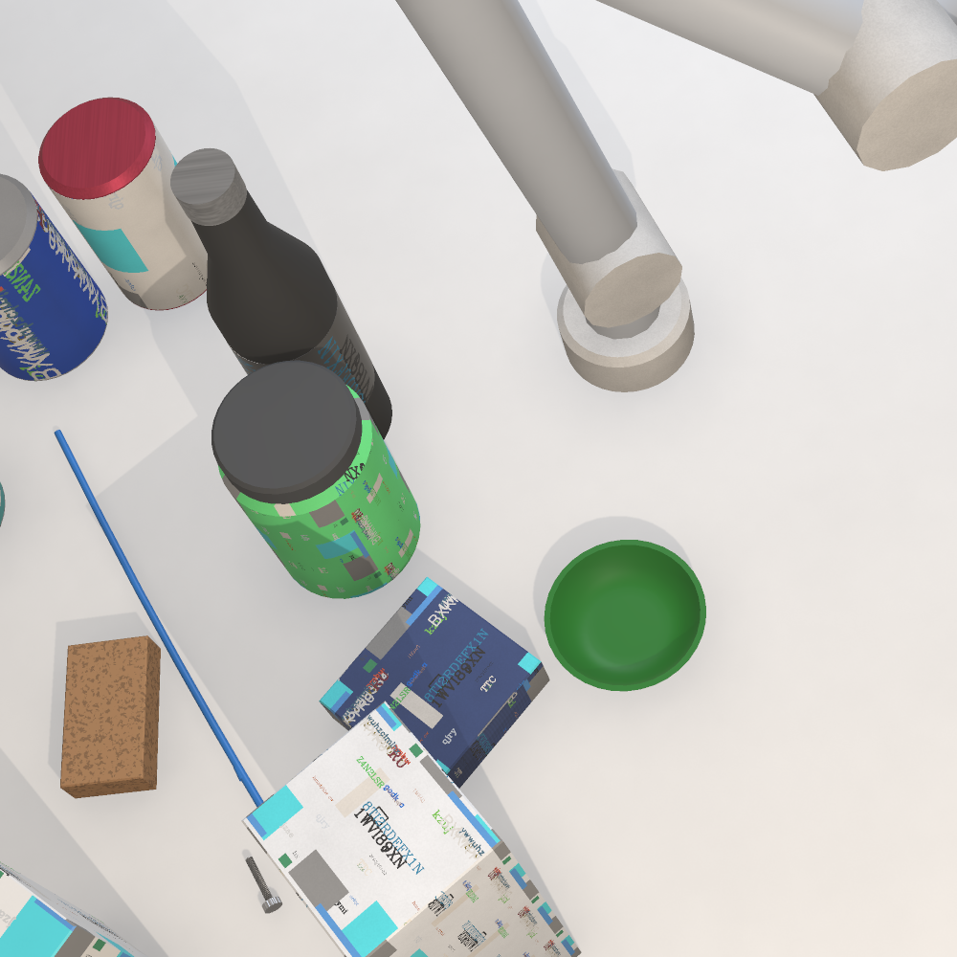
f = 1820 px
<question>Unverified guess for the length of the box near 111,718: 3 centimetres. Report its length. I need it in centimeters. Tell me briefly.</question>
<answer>Around 8 centimetres, longest side.</answer>
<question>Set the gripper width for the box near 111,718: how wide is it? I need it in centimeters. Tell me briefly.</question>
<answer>Looks like 4.8 centimetres.</answer>
